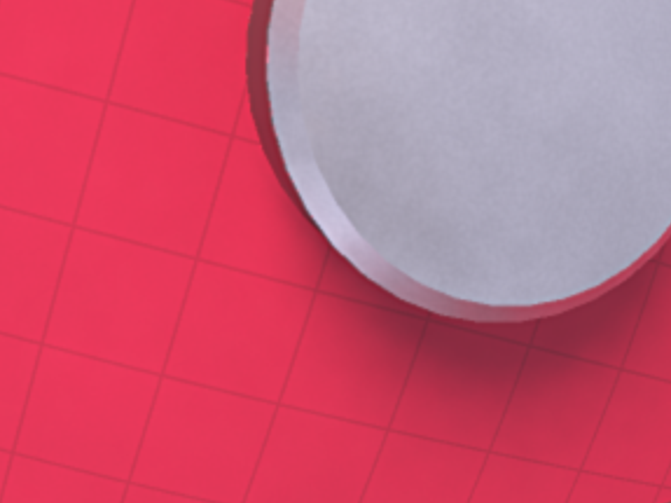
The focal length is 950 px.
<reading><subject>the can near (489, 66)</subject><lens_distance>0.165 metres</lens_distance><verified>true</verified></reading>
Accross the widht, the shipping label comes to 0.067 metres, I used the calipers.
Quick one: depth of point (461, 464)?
0.225 metres
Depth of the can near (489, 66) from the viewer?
0.165 metres
